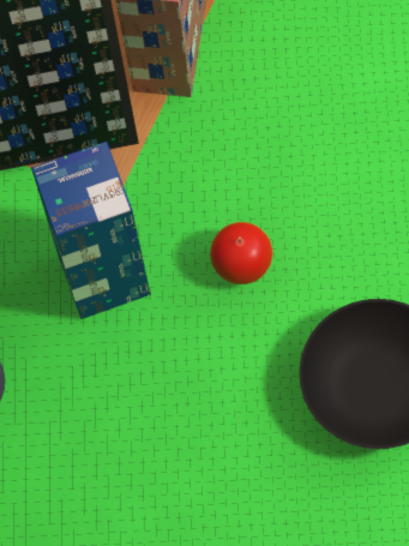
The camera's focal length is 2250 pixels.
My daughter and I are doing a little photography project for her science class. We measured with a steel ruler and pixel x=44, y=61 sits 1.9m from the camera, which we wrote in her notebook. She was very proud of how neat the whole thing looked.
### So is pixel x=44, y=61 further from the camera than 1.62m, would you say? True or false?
true

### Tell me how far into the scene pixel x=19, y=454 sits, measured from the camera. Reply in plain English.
The camera is 2.06m from pixel x=19, y=454.

